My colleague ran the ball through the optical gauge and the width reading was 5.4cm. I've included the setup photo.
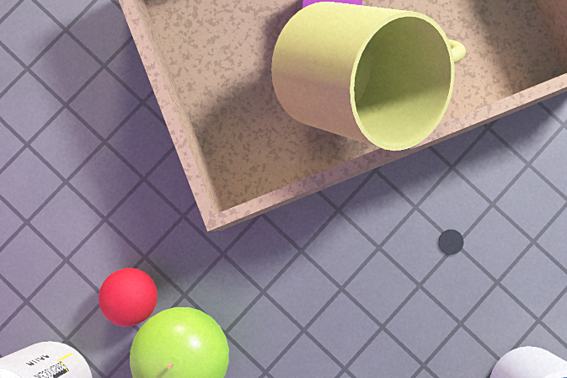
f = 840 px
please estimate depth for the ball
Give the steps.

Actual size: about 5.4 cm (given)
Endpoints: (100, 304), (156, 290)
Size in pixels = sqrt((156 - 100)^2 + (304 - 290)^2) = 58 px
Depth = focal length * actual size / size in pixels = 840 * 5.4 / 58 = 78.2 cm
